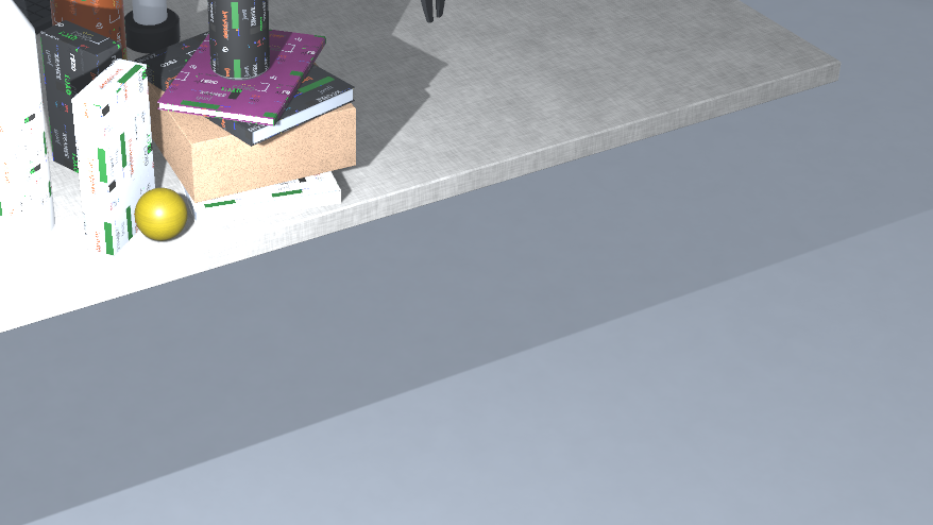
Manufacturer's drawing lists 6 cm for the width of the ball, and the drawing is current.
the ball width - 6 cm
